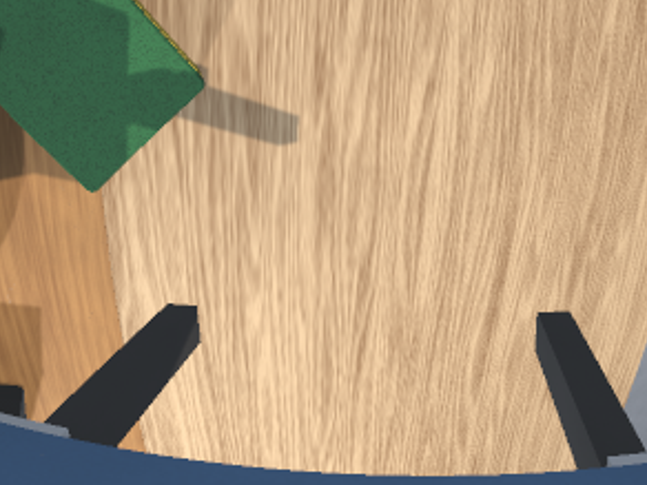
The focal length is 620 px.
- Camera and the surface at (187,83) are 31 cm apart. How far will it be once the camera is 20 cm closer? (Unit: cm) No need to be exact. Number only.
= 11
